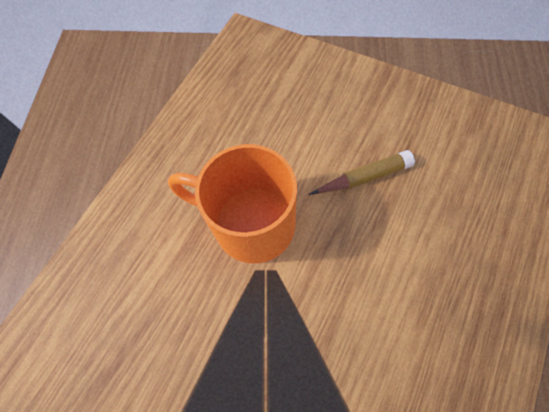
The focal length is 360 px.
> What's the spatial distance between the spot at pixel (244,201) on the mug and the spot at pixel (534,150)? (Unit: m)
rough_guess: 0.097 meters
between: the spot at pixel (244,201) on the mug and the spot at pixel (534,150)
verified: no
about 0.304 meters
